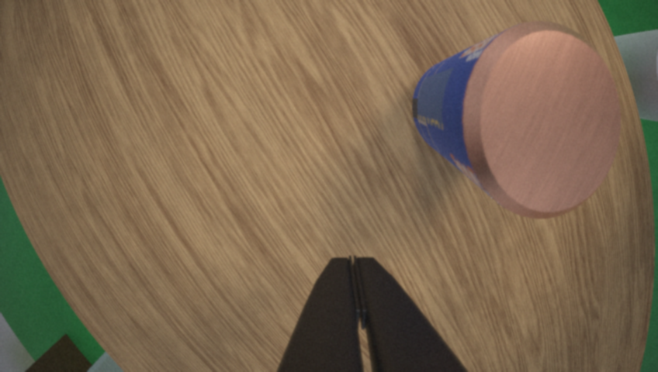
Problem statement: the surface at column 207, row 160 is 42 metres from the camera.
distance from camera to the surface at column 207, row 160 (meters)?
It looks closer to 0.225 metres, so I'd double-check that 42 metres.
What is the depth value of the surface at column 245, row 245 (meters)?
0.241 metres.
